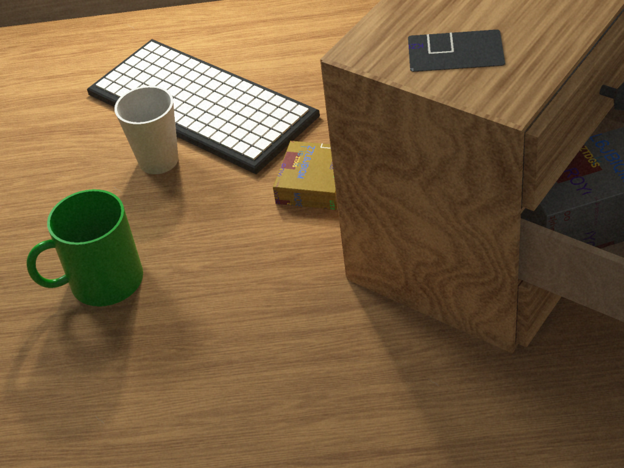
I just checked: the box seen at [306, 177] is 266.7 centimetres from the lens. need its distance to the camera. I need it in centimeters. 266.7 cm.
